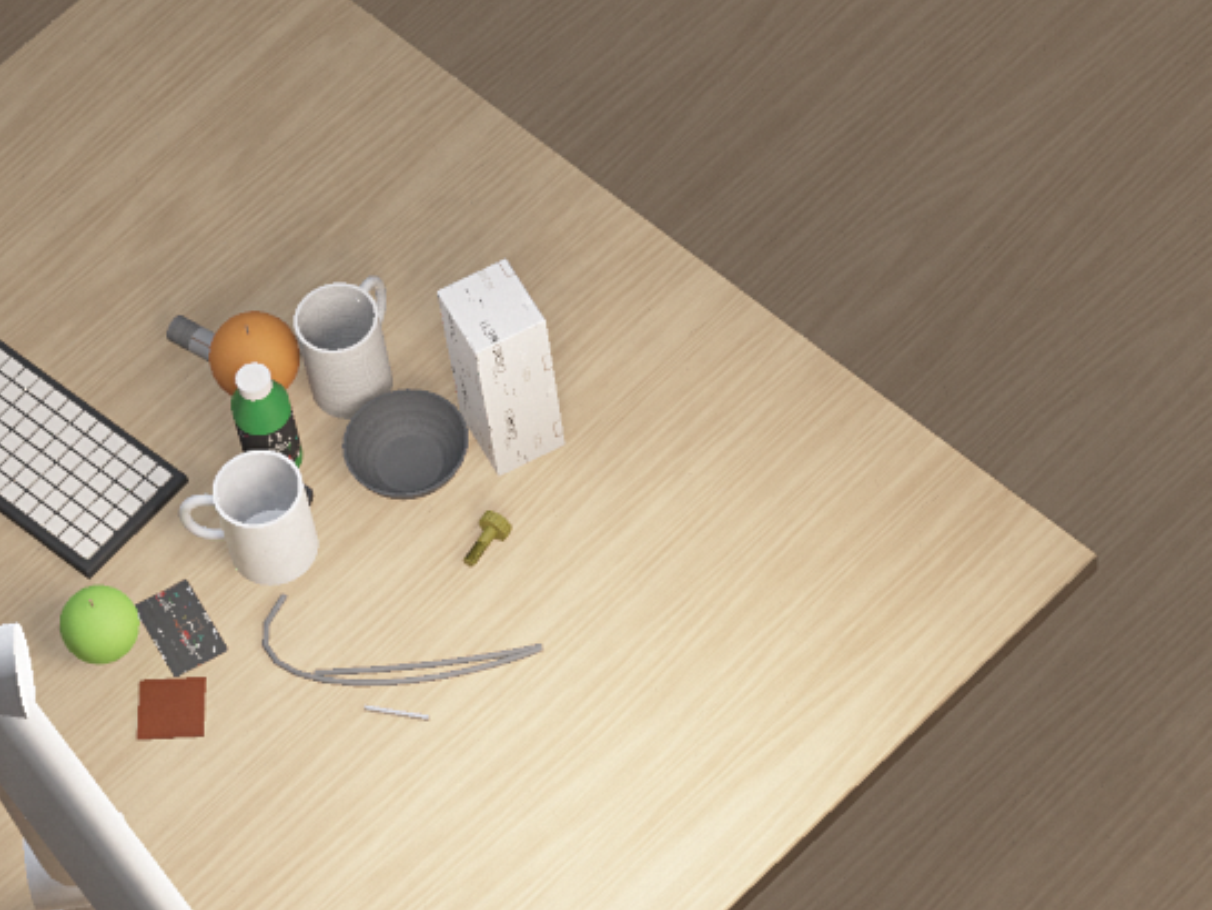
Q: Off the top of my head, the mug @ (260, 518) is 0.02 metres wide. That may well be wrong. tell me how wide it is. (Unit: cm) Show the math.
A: Distance from the camera ≈ 350.6 cm
Endpoints: (217, 474), (308, 565)
Size in pixels = √((308 − 217)² + (565 − 474)²) = 129 px
Focal length ≈ 4010 px
True size = distance from the camera × size in pixels ÷ focal length = 350.6 × 129 ÷ 4010 = 11.3 cm
